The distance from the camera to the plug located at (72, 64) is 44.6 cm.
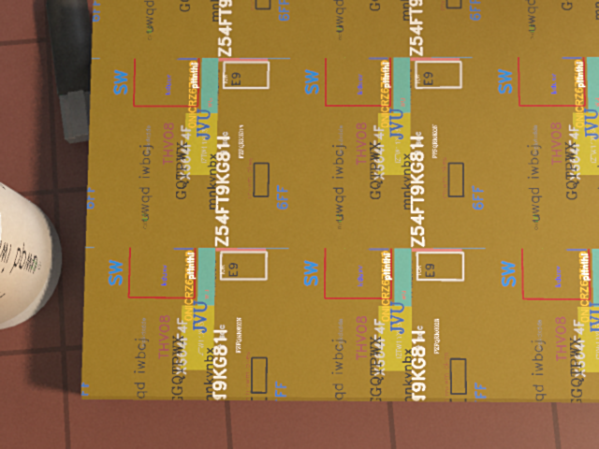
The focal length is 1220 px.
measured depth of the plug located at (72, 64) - 44.6 cm
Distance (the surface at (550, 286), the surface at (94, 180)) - 15.7 cm
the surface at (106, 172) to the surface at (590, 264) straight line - 16.6 cm
